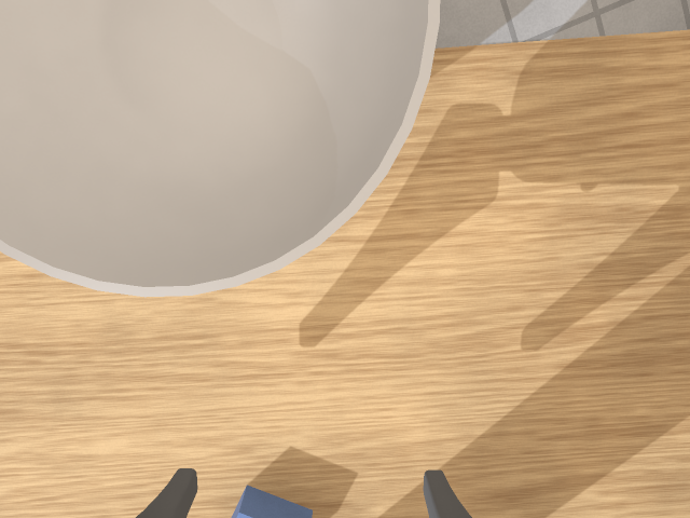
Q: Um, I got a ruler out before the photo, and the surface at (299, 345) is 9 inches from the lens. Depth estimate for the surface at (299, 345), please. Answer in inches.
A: 9 inches
